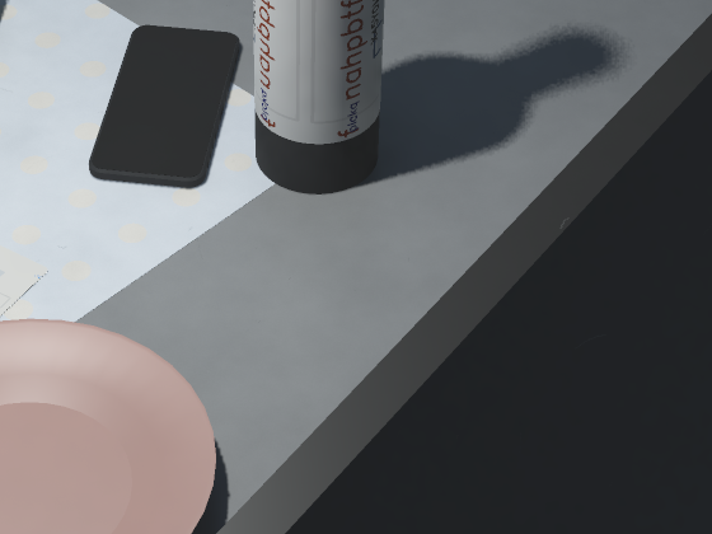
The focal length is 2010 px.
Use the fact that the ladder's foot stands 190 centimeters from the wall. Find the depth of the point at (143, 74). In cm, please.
128.6 centimeters from the camera.
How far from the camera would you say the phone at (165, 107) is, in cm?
About 126.2 centimeters from the camera.
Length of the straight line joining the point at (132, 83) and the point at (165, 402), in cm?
My estimate is 28.4 centimeters.
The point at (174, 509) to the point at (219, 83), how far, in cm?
Looks like 35.4 centimeters.
